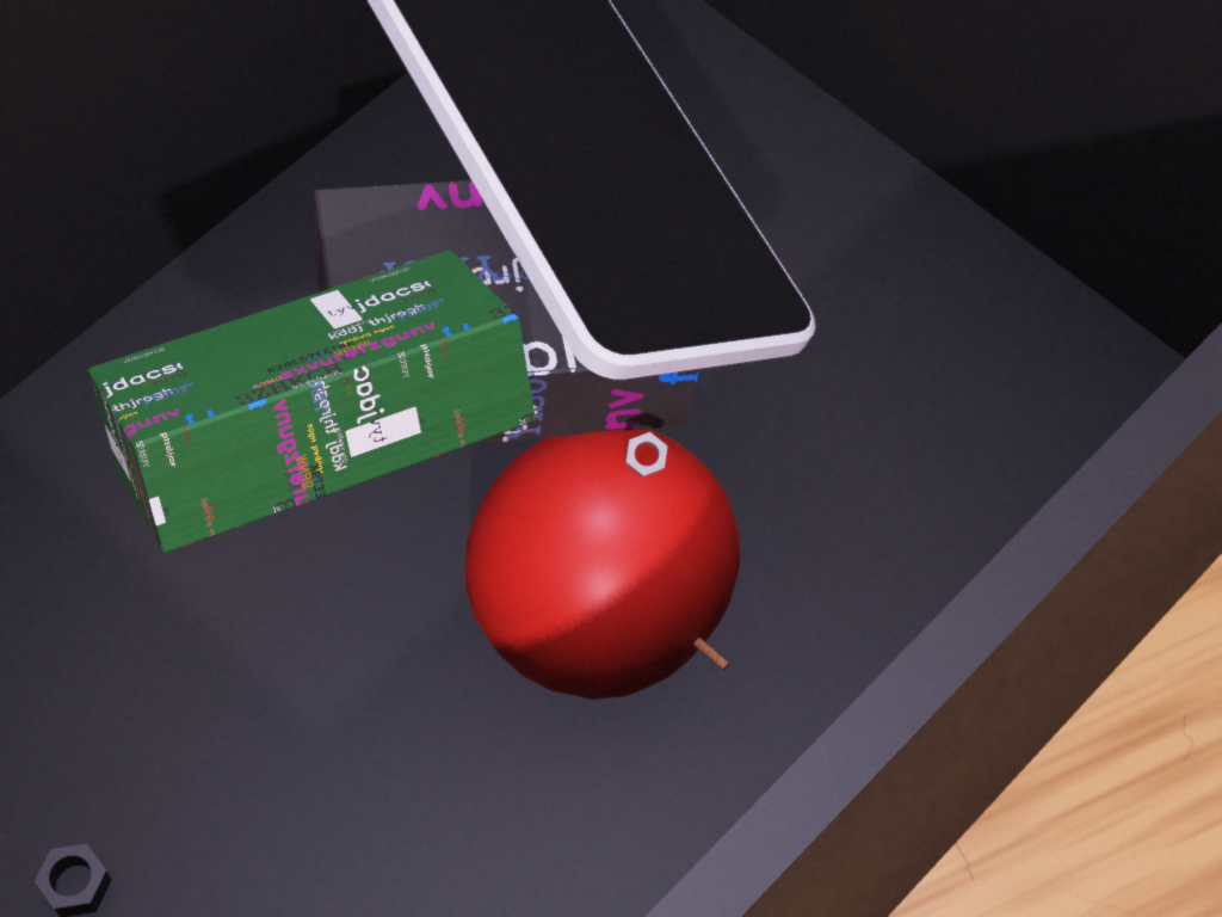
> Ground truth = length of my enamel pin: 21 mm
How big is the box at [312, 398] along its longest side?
~97 mm
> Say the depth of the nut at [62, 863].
~594 mm
